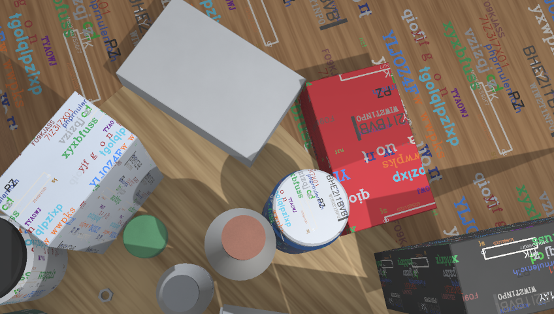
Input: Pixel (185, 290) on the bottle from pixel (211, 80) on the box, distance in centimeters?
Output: The distance is about 23.1 centimetres.
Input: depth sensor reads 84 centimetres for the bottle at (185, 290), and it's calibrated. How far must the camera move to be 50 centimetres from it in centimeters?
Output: That would be 34 centimetres.
